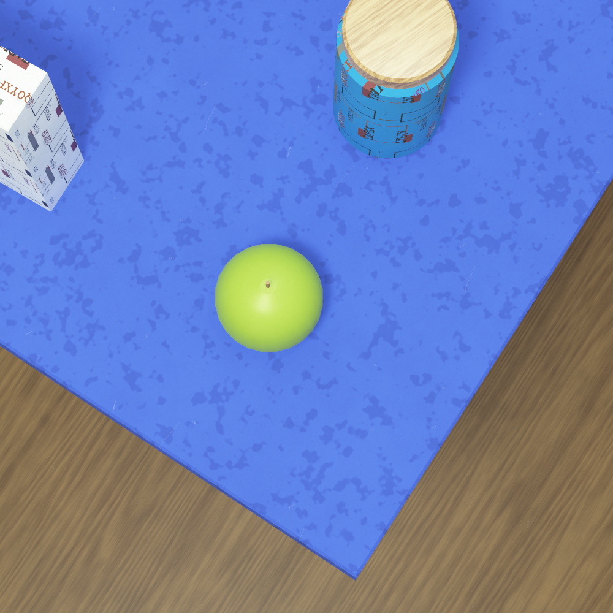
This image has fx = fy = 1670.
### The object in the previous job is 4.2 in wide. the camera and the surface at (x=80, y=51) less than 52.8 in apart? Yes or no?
Yes

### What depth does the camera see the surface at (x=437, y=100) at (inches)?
41.6

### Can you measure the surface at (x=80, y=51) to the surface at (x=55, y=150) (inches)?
4.7

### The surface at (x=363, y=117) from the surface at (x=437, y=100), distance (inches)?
1.9

